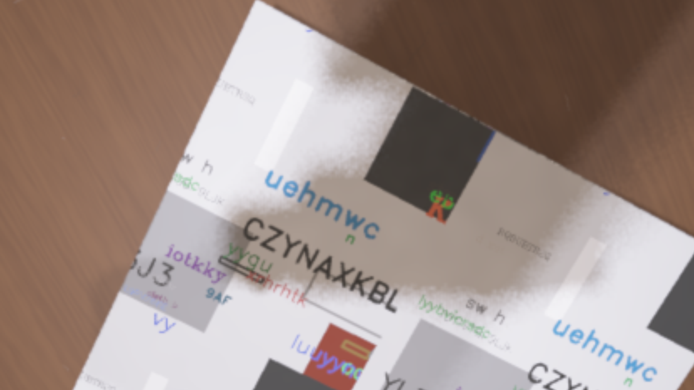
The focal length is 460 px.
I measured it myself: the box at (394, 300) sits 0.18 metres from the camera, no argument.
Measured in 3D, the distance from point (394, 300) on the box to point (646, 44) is 0.158 metres.
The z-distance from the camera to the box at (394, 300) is 0.18 metres.
